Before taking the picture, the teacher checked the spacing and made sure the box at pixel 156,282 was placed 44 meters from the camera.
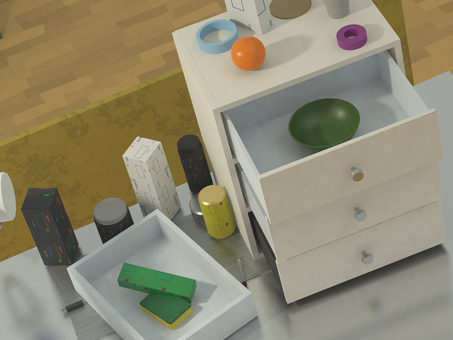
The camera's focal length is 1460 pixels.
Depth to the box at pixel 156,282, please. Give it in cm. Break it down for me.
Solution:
44 meters can't be right, so I'll go by the picture.
Actual size: about 5.3 cm
Endpoints: (154, 294), (159, 271)
Size in the image = sqrt((159 - 154)^2 + (294 - 271)^2) = 24 px
Depth = focal length * actual size / size in the image = 1460 * 5.3 / 24 = 322.4 cm
